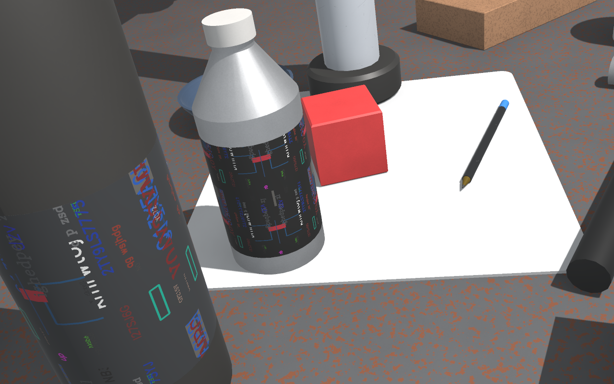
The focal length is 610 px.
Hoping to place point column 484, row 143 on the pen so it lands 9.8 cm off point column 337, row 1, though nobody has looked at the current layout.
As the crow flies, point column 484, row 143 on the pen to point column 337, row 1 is 19.4 cm.
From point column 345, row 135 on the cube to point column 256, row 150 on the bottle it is 13.1 cm.
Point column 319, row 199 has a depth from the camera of 49.1 cm.
